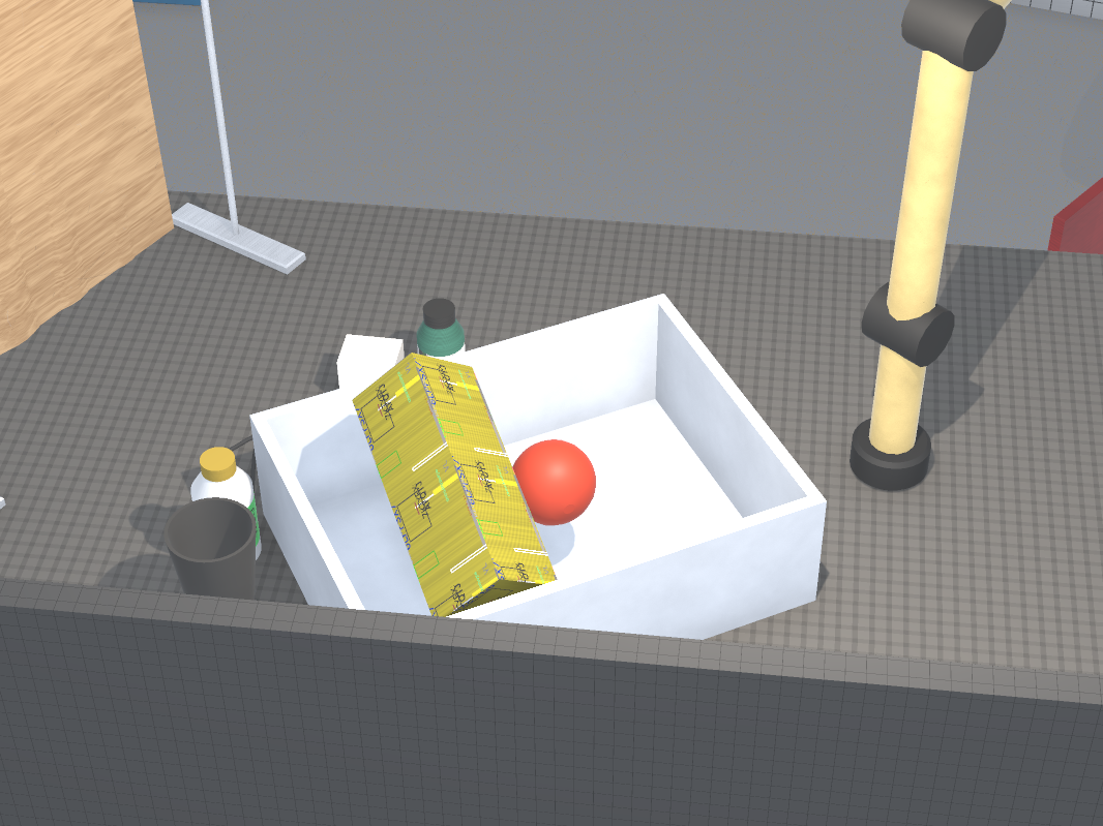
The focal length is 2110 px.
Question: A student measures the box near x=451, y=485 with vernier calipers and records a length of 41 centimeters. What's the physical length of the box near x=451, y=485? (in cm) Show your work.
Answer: Real span ≈ 41.0 cm (your figure)
No estimate is needed, so the answer is 41.0 cm.
